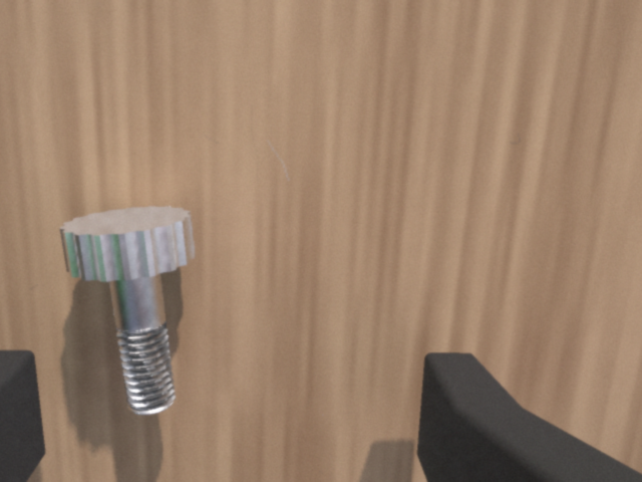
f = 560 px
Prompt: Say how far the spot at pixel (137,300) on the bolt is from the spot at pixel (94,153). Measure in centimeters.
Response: It's about 3 centimetres.

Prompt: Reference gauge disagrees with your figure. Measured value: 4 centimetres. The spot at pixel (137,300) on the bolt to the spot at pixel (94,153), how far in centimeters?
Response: Based on your figure, 4 centimetres.

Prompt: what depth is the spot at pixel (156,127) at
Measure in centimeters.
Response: It's 14 centimetres away.

